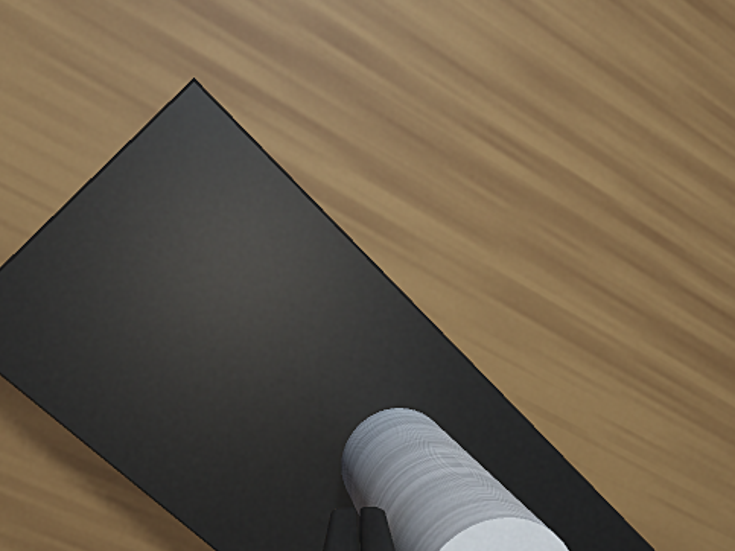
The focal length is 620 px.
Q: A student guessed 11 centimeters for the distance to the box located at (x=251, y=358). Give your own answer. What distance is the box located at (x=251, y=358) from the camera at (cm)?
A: Roughly 14.1 centimeters.
